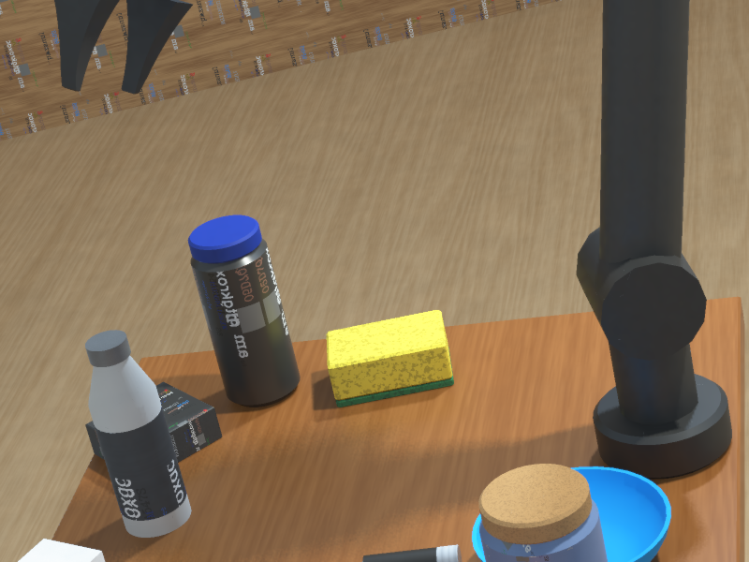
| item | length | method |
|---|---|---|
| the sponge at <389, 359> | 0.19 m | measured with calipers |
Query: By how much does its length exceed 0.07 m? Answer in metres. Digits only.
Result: 0.12
